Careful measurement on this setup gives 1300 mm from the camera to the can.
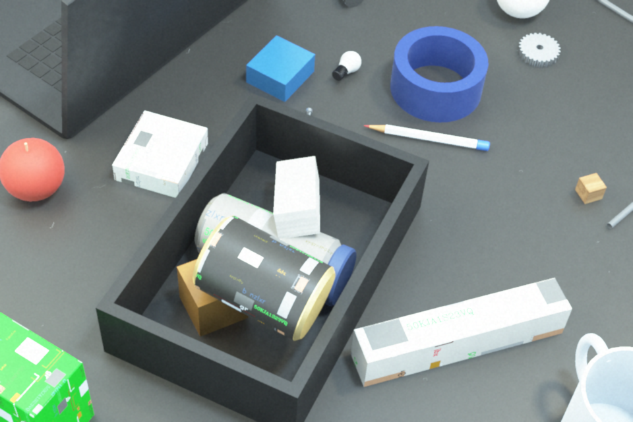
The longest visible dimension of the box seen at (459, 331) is 280 mm.
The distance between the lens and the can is 1300 mm.
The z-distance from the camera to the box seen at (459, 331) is 1384 mm.
